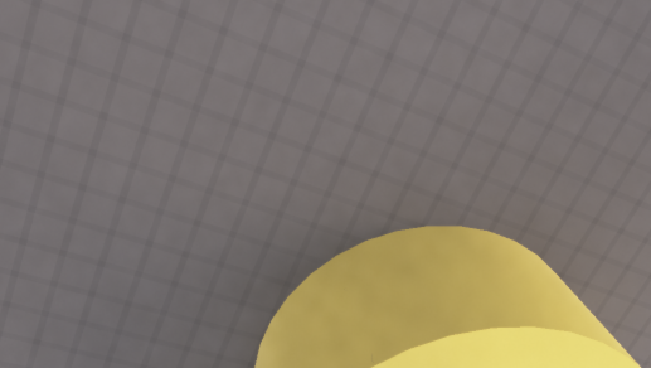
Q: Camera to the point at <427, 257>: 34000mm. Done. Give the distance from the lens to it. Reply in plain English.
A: 34000mm can't be right. It looks like about 154mm.
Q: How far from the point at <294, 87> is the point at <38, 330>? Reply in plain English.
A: Looks like 92mm.
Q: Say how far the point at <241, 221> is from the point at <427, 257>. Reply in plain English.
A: About 48mm.
